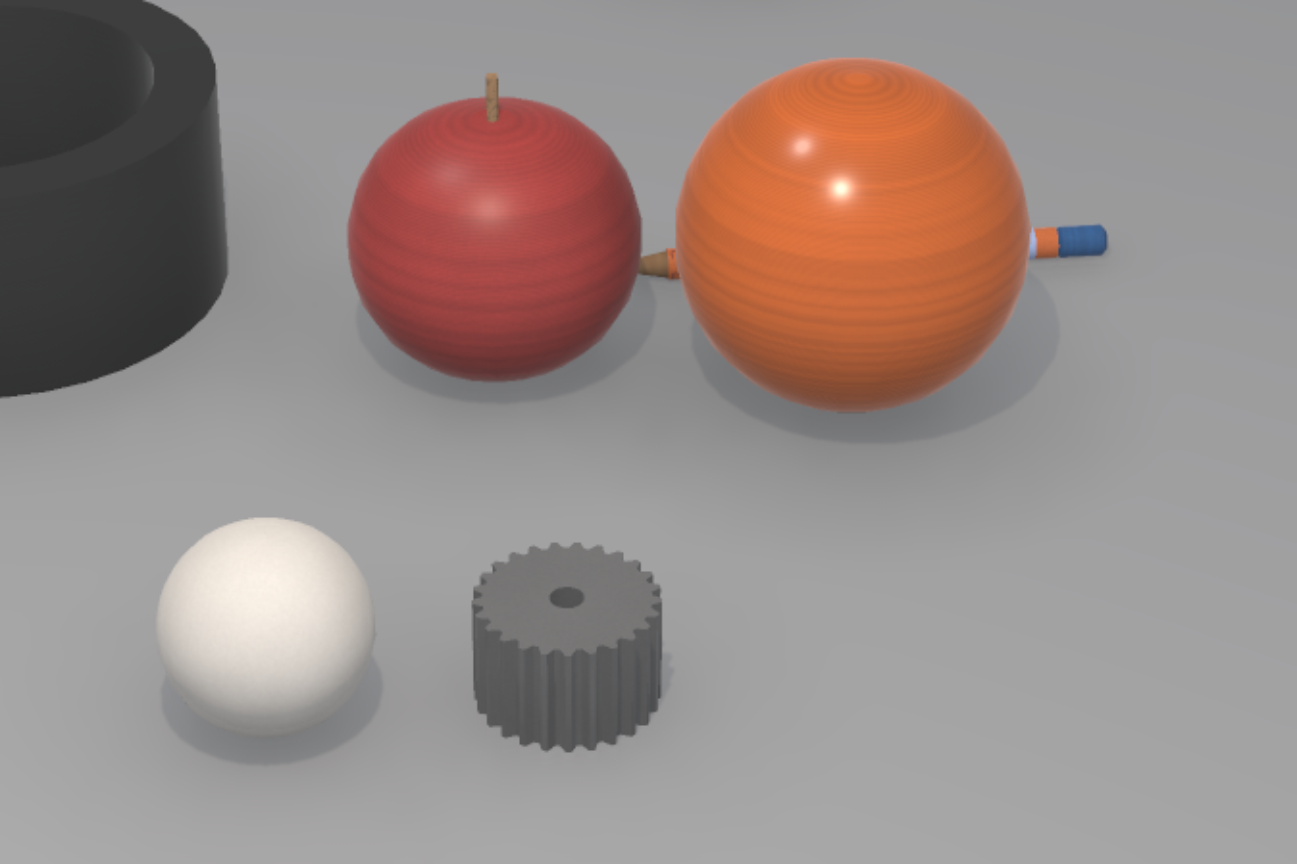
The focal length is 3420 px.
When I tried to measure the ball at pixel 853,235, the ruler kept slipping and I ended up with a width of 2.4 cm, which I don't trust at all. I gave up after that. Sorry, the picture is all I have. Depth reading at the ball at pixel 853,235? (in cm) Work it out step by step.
Actual span ≈ 7.1 cm
Opposite edges: (676, 235), (1030, 235)
Span in the image = 1030 - 676 = 354 px
Distance from the camera = focal length · actual span / span in the image = 3420 · 7.1 / 354 = 68.6 cm
